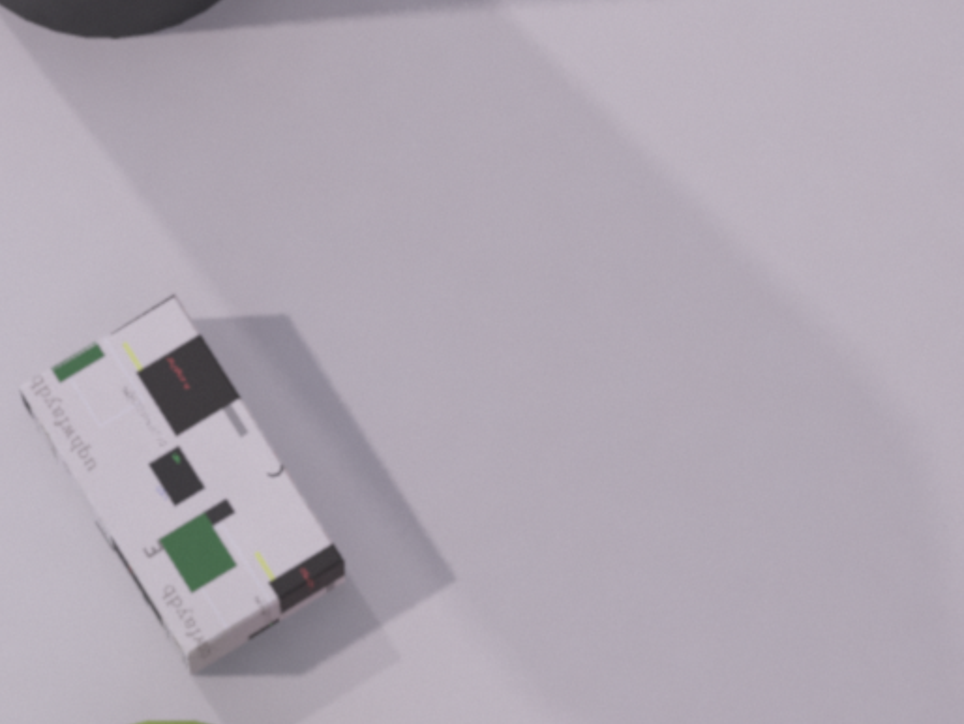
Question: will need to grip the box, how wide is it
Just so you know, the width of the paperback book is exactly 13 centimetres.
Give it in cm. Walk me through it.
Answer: Depth ≈ 117.7 cm
Endpoints: (104, 533), (263, 433)
Apparent size = √((263 - 104)² + (533 - 433)²) = 188 px
Focal length ≈ 5060 px
Actual size = depth × apparent size / focal length = 117.7 × 188 / 5060 = 4.4 cm
